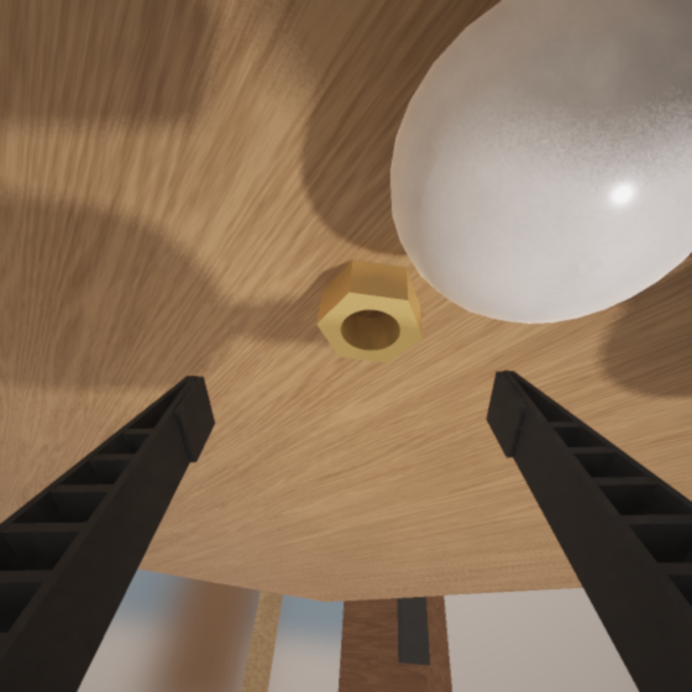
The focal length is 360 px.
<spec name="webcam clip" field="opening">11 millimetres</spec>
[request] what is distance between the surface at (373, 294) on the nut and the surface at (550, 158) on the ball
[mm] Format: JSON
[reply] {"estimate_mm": 68}
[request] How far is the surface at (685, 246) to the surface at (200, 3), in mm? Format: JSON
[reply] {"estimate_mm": 101}
